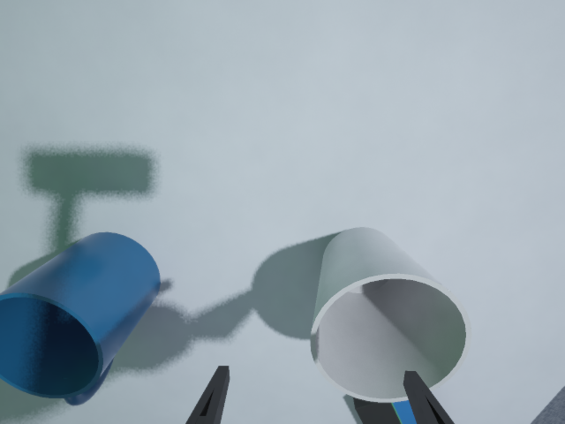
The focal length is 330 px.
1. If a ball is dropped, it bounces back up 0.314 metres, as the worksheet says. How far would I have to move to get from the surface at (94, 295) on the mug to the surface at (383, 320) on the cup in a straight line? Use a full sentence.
Measured in 3D, the distance from the surface at (94, 295) on the mug to the surface at (383, 320) on the cup is 0.206 metres.
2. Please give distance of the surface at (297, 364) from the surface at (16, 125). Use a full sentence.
Going straight from the surface at (297, 364) to the surface at (16, 125) covers 0.314 metres.
